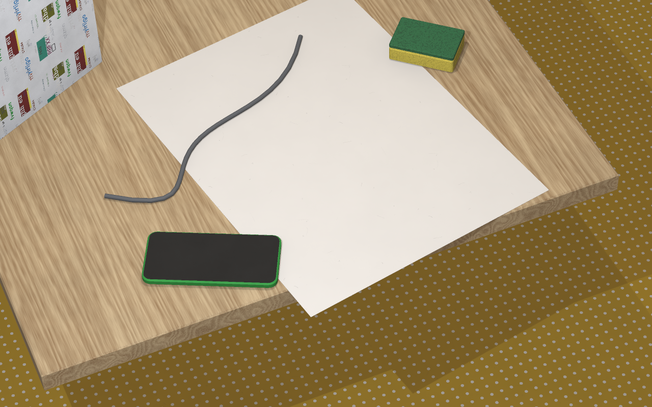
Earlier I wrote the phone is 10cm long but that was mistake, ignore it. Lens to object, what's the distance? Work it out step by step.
Actual span ≈ 15.8 cm
Edge pixels: (144, 257), (279, 261)
Apparent span = √((279 - 144)² + (261 - 257)²) = 135 px
Focal length ≈ 1840 px
Distance = focal length × actual span / apparent span = 1840 × 15.8 / 135 = 215.3 cm
